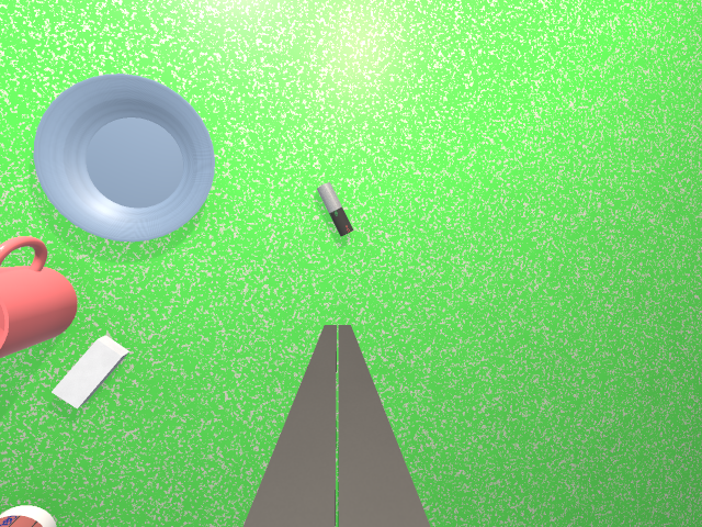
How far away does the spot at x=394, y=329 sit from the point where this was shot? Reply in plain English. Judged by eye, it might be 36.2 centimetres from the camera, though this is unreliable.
Measured from the camera, the spot at x=394, y=329 is 46.2 centimetres away.
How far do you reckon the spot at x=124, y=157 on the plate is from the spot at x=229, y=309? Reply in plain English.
Straight-line distance, the spot at x=124, y=157 on the plate to the spot at x=229, y=309: 20.6 centimetres.
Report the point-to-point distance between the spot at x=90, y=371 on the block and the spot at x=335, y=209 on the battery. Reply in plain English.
The segment joining the spot at x=90, y=371 on the block and the spot at x=335, y=209 on the battery has a length of 32.5 centimetres.
